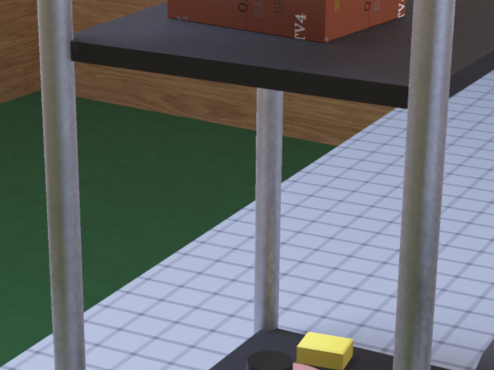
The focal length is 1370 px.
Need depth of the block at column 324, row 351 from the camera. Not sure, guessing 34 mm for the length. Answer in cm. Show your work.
Physical size ≈ 4.4 cm
Edges: (296, 346), (352, 356)
Size in the image = sqrt((352 - 296)^2 + (356 - 346)^2) = 57 px
Depth = focal length * physical size / size in the image = 1370 * 4.4 / 57 = 105.8 cm
